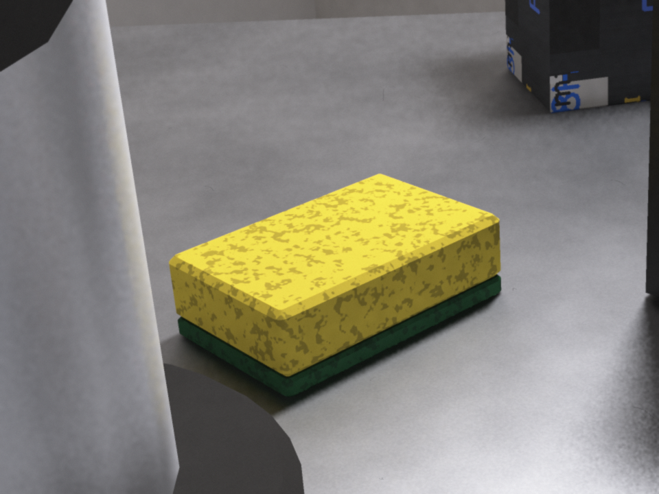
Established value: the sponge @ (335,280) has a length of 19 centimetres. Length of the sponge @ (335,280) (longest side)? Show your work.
Actual size = 19.0 cm, as given
So the length is 19.0 cm.
